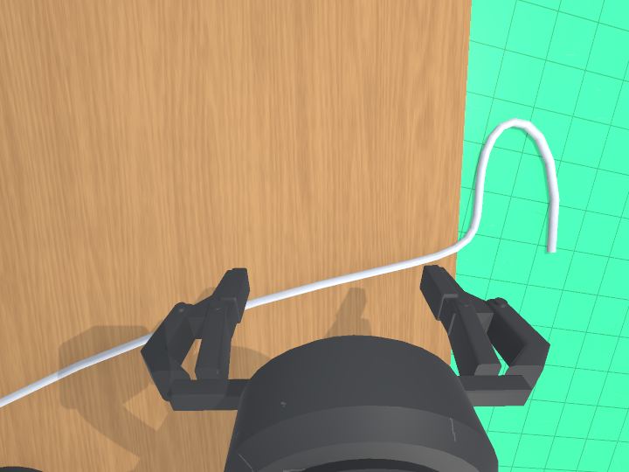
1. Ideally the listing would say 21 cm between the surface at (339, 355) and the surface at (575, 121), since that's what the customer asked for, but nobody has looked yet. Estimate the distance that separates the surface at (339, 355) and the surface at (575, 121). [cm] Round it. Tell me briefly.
Around 26 cm.
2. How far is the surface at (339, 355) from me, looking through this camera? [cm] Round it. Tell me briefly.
About 7 cm from the camera.
